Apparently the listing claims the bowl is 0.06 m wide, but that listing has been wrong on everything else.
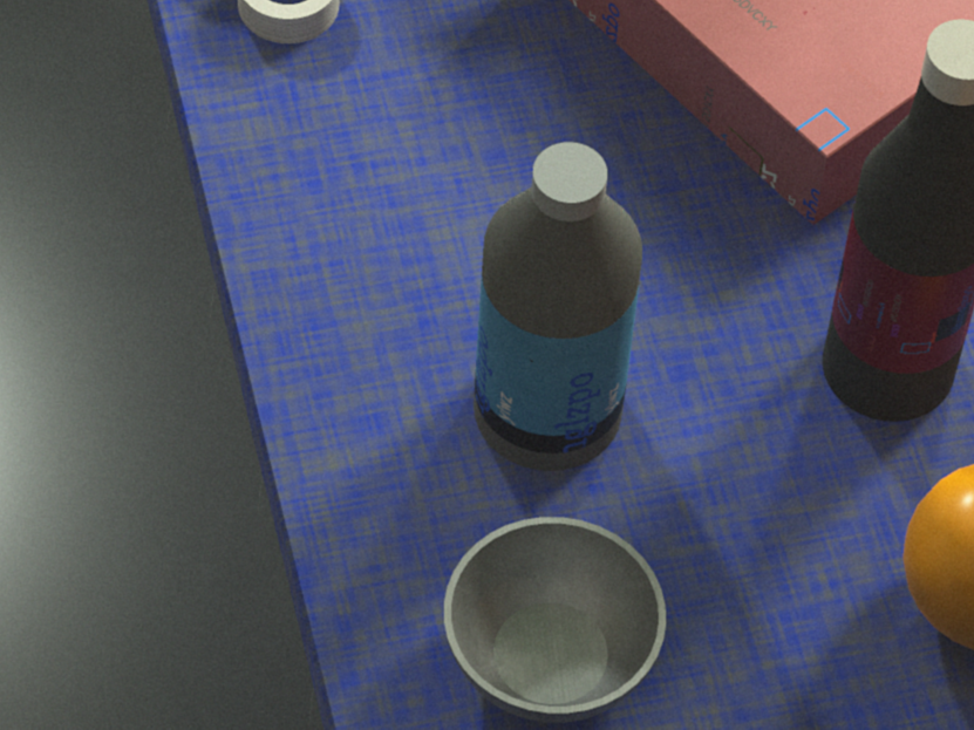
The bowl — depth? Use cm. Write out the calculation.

Physical size ≈ 8.9 cm
Edge pixels: (478, 542), (629, 693)
Size in the image = sqrt((629 - 478)^2 + (693 - 542)^2) = 214 px
Focal length ≈ 3490 px
Depth = focal length * physical size / size in the image = 3490 * 8.9 / 214 = 145.1 cm
